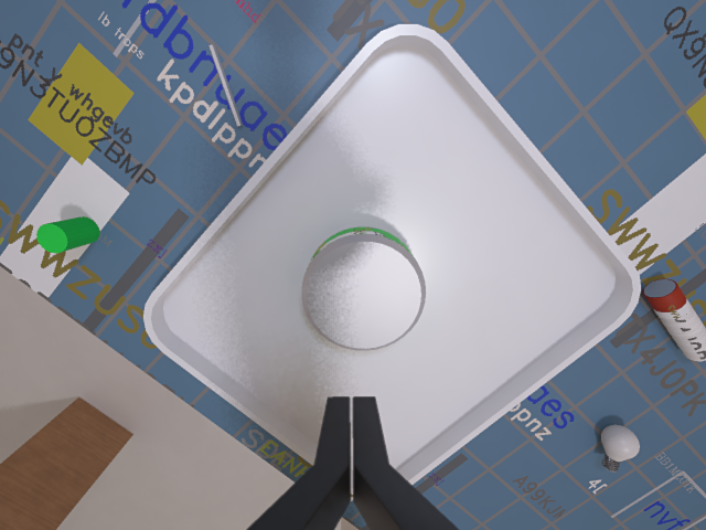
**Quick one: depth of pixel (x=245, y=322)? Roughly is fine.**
Pixel (x=245, y=322) sits about 0.28 metres away.

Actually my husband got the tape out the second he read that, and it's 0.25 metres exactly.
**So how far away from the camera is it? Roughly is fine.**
0.25 metres, going by the figure you gave.

